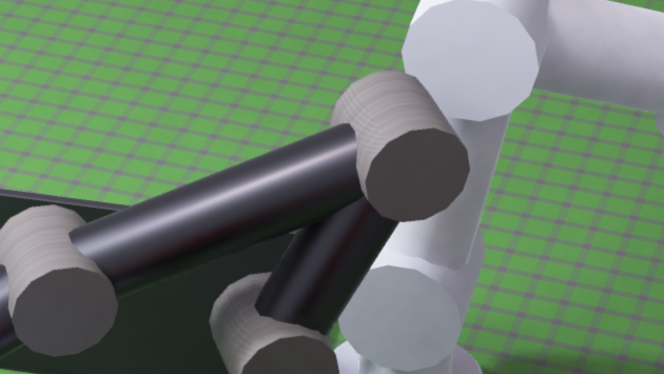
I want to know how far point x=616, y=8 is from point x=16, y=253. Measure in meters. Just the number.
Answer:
0.5
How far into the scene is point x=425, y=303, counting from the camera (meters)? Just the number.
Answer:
1.89
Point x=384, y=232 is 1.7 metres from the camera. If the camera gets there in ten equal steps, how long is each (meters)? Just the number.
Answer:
0.17
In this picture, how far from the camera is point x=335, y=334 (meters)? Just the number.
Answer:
2.08
